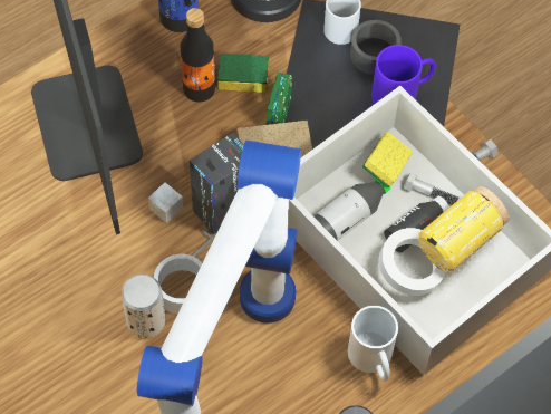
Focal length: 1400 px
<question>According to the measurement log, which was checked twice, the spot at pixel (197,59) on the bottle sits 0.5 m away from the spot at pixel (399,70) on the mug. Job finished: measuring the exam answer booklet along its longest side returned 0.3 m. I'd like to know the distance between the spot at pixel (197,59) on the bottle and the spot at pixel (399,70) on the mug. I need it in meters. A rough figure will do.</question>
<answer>0.5 m</answer>
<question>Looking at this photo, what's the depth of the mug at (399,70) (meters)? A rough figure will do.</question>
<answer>around 3.3 m</answer>
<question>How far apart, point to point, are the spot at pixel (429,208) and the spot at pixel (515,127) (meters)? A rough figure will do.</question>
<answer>around 1.4 m</answer>
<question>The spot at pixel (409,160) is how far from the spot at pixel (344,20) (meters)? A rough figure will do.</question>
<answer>around 0.4 m</answer>
